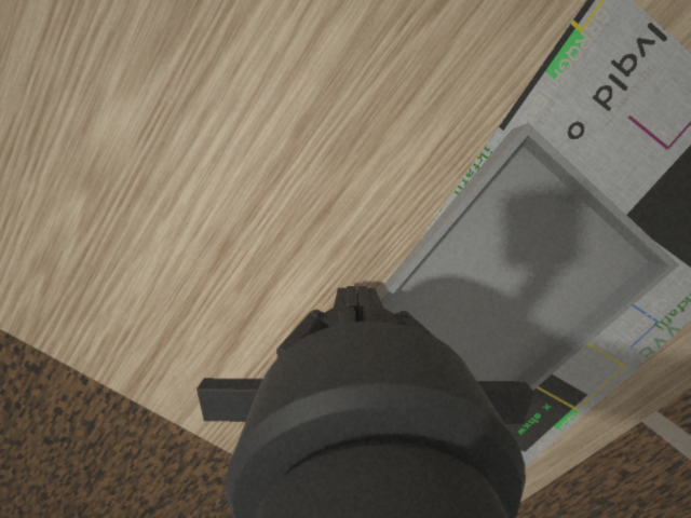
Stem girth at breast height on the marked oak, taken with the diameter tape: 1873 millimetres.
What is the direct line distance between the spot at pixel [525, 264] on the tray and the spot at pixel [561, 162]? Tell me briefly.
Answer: Somewhere around 67 millimetres.
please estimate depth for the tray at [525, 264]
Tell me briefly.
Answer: Roughly 171 millimetres from the viewpoint.
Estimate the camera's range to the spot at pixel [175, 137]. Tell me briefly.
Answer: Its depth is about 153 millimetres.
